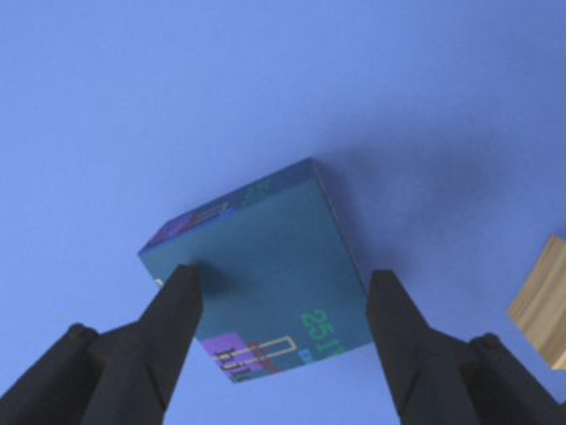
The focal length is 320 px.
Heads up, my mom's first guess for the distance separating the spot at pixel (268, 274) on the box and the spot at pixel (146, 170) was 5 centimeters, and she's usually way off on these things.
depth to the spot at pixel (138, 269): 14 centimeters.
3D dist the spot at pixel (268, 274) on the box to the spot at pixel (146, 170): 7 centimeters.
